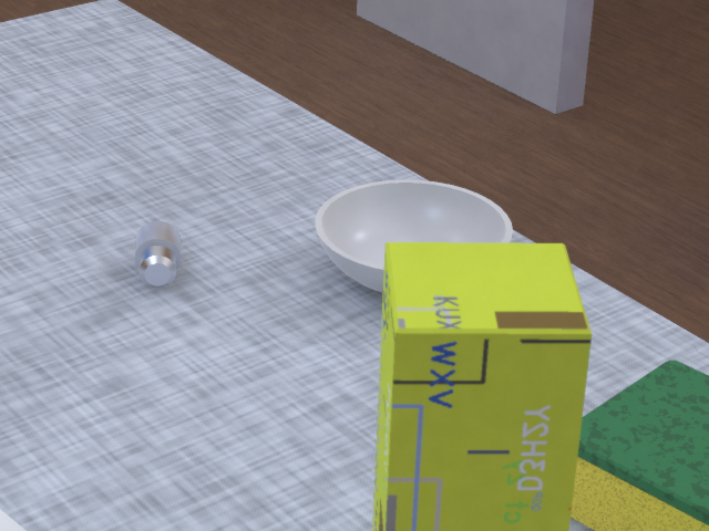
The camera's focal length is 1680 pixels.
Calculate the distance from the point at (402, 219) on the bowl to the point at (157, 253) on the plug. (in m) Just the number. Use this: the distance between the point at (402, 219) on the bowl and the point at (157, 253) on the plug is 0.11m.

0.11

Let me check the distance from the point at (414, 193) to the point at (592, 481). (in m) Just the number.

0.208

